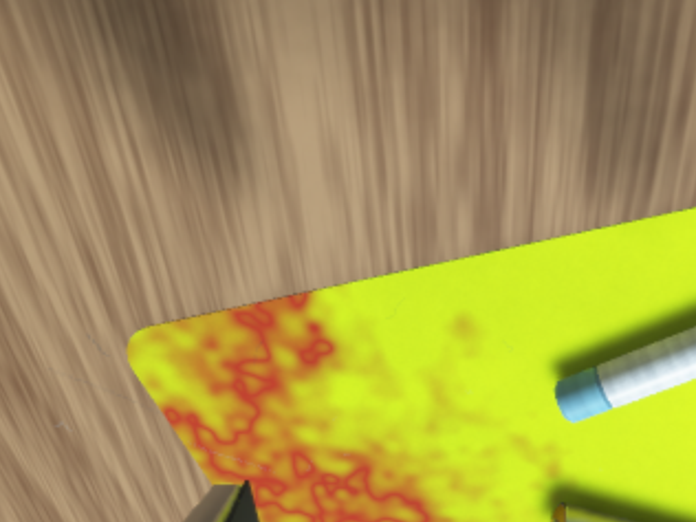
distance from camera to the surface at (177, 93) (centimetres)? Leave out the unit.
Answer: 13
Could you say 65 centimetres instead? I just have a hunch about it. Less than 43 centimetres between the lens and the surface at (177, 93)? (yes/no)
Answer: Yes.
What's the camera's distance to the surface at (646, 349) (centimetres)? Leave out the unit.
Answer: 13
